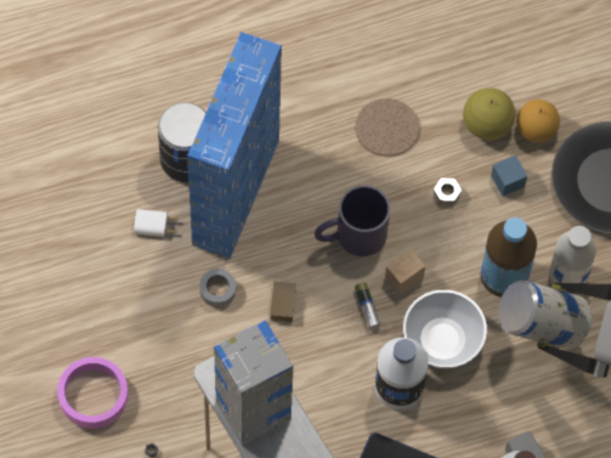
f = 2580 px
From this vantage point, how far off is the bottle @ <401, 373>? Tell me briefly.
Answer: Measured from the camera, the bottle @ <401, 373> is 11.1 feet away.
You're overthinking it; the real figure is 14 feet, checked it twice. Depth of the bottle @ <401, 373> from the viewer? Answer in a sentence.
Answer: The camera sees the bottle @ <401, 373> at a depth of 14 feet.
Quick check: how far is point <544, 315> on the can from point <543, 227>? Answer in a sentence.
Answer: In the real scene, point <544, 315> on the can and point <543, 227> are separated by 1 foot, point to point.
